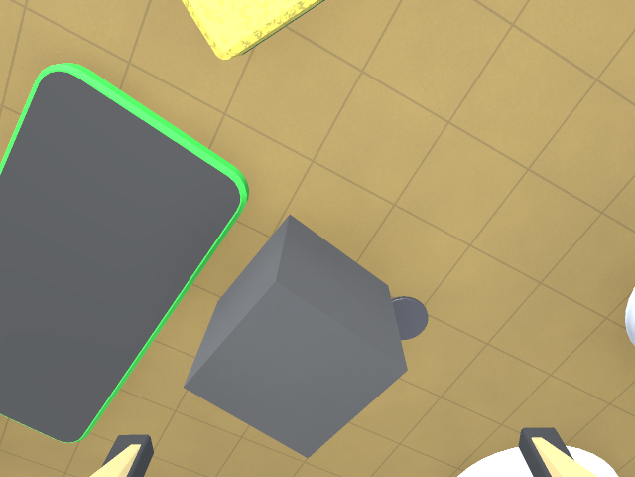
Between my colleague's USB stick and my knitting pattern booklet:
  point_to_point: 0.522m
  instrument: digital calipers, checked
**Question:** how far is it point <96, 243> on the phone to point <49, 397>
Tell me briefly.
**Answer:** About 0.083m apart.

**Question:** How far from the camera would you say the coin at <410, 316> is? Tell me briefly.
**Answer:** Around 0.183m.

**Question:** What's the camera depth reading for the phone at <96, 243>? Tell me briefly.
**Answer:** It's 0.165m away.

